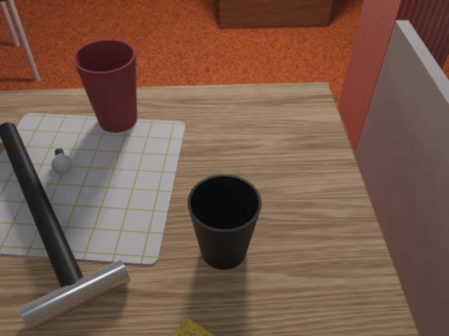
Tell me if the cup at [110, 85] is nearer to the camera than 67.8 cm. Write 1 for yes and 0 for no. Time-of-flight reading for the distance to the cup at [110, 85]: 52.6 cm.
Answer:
1
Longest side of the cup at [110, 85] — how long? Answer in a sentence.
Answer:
The span of the cup at [110, 85] along its longest direction is 11.5 cm.
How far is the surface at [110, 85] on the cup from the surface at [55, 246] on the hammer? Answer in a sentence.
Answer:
From the surface at [110, 85] on the cup to the surface at [55, 246] on the hammer it is 19.5 cm.
